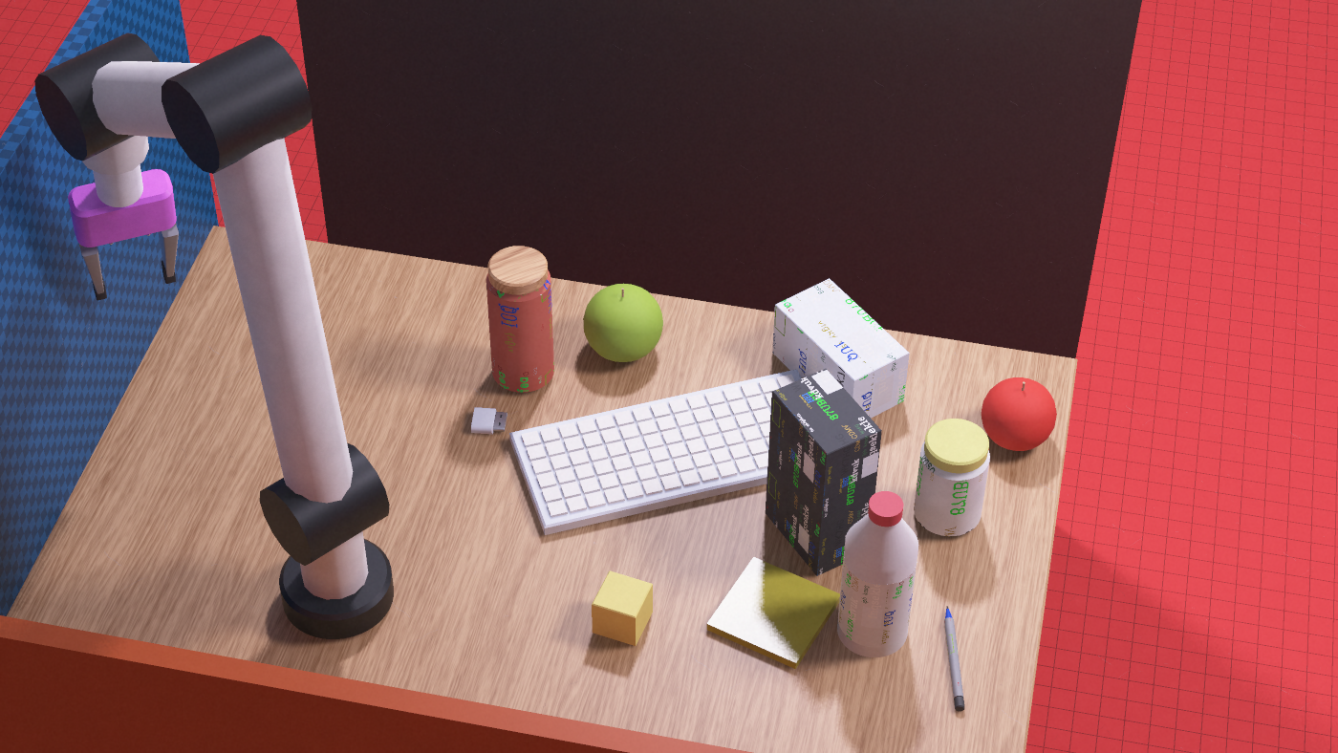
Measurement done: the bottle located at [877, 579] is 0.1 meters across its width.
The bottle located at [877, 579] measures 0.1 meters across.
